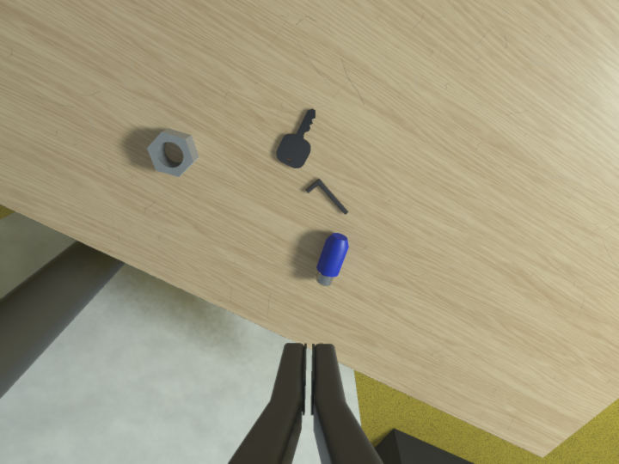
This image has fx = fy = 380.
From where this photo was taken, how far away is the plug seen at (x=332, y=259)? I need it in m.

0.33 meters

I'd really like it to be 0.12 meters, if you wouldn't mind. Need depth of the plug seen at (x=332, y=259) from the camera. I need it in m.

0.33 meters

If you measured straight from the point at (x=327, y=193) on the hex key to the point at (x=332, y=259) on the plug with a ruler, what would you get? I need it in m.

0.06 meters

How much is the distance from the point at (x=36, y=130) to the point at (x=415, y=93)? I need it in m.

0.31 meters

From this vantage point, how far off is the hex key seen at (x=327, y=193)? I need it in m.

0.33 meters

